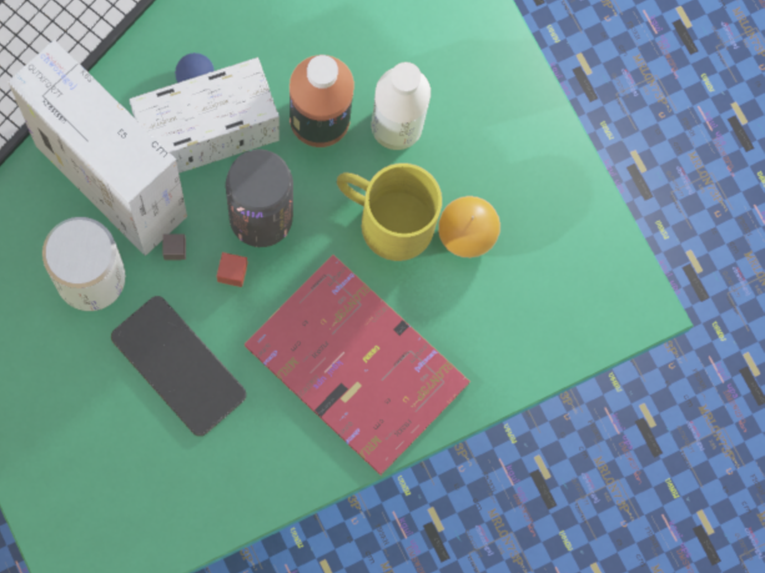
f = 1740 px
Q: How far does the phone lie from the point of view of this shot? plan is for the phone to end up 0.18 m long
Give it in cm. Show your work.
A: Real size ≈ 14.9 cm
Edges: (132, 313), (225, 418)
Size in the image = √((225 - 132)² + (418 - 313)²) = 140 px
Distance = focal length × real size / size in the image = 1740 × 14.9 / 140 = 185.2 cm
